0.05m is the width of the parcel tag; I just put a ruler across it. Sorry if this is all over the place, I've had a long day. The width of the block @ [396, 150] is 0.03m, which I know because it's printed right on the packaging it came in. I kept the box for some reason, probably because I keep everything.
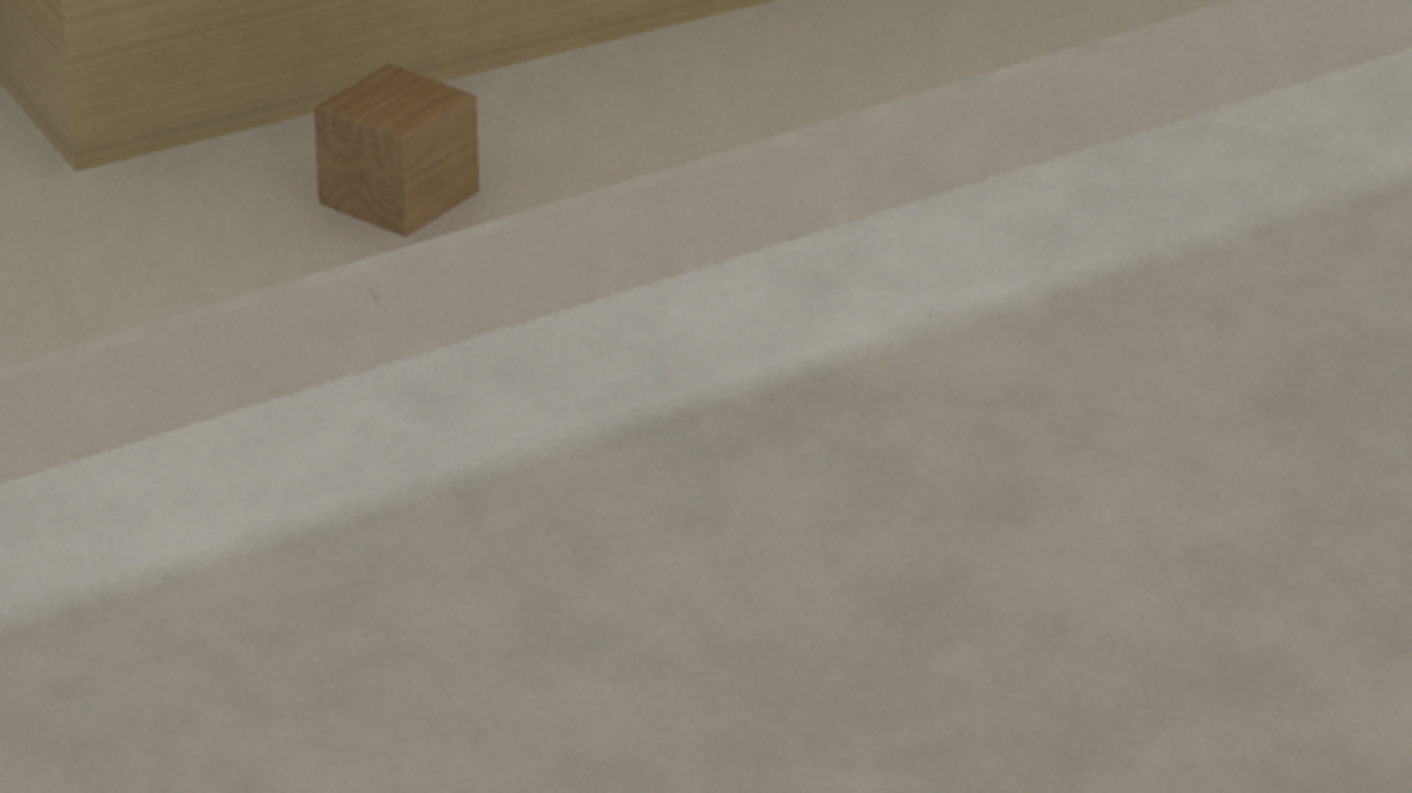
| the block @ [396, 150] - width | 0.03m |
